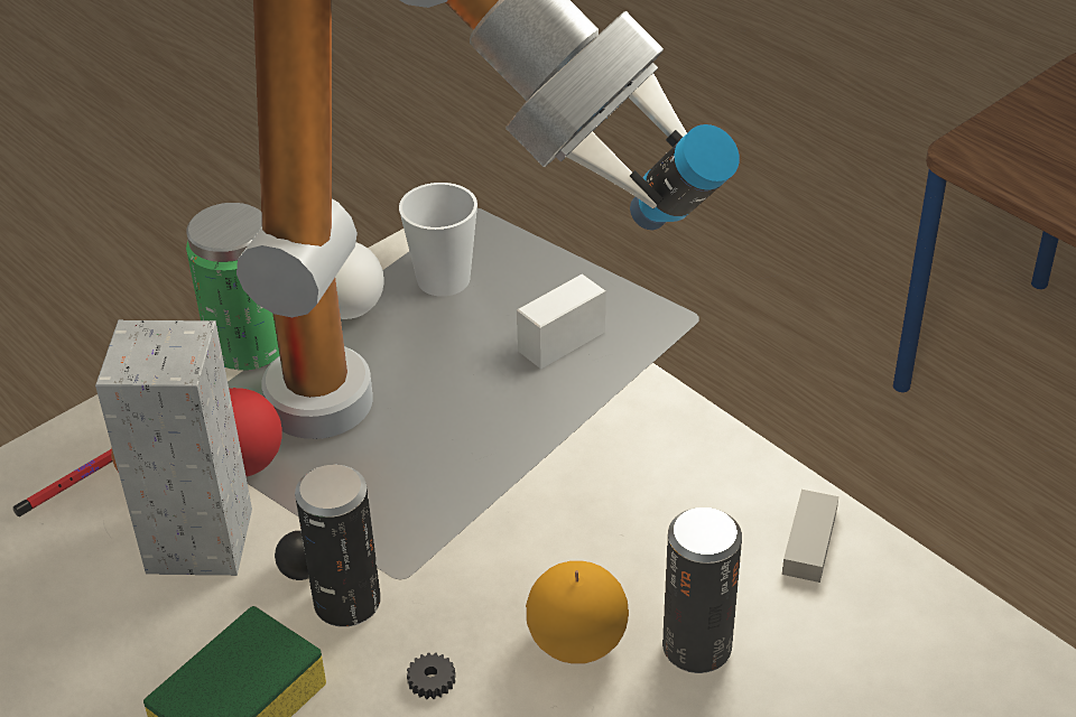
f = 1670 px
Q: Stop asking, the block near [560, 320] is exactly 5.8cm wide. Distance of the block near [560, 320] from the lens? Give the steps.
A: Physical span ≈ 5.8 cm (your figure)
Endpoints: (546, 293), (576, 347)
Span in pixels = sqrt((576 - 546)^2 + (347 - 293)^2) = 62 px
Depth = focal length * physical span / span in pixels = 1670 * 5.8 / 62 = 156.2 cm
